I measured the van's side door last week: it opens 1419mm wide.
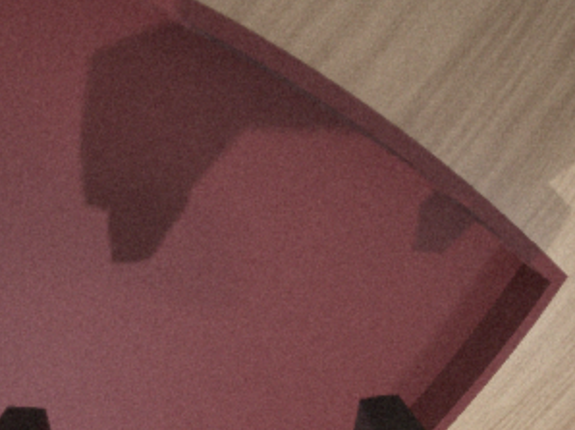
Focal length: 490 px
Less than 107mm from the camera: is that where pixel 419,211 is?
No
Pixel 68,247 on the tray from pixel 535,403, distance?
Around 182mm, point to point.
